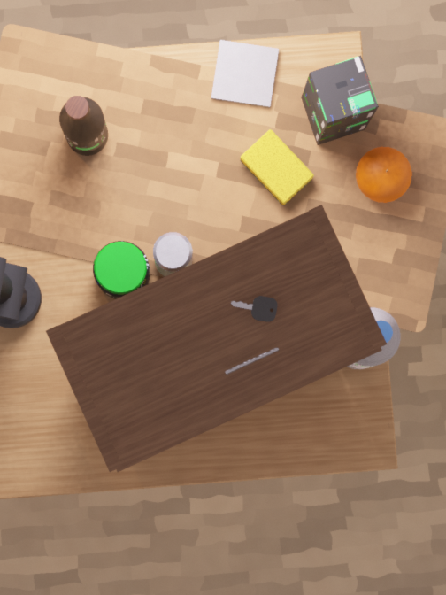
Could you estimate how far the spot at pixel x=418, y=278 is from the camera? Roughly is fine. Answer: ~2.6 m
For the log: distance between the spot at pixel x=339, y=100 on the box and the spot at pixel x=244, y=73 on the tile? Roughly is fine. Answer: ~0.2 m
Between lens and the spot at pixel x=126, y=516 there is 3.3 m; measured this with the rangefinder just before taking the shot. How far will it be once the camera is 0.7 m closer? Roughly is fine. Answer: 2.6 m
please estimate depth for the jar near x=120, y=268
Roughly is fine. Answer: ~2.4 m
